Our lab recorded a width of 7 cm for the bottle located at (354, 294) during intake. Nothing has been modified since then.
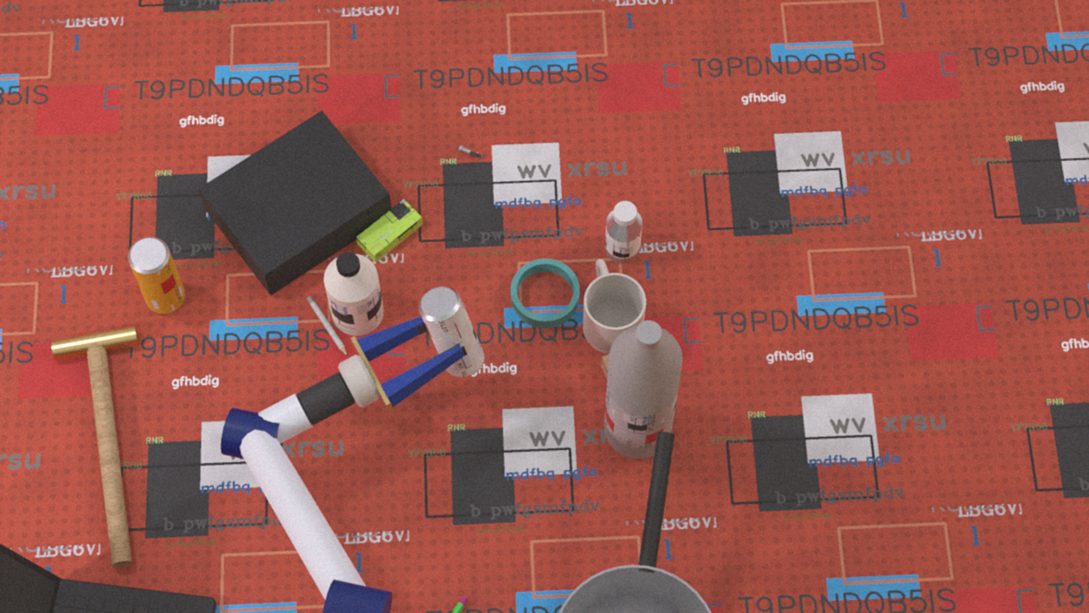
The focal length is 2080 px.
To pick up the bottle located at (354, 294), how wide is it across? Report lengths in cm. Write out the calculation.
Physical span = 7.0 cm (as stated)
No estimate is needed, so the answer is 7.0 cm.
